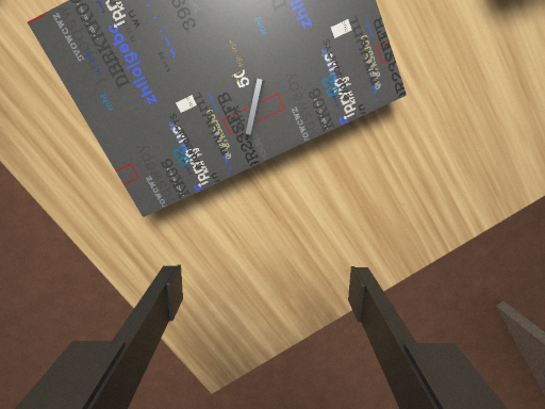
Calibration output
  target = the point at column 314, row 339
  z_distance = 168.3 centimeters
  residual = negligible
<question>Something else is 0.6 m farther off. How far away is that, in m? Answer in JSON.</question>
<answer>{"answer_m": 2.283}</answer>
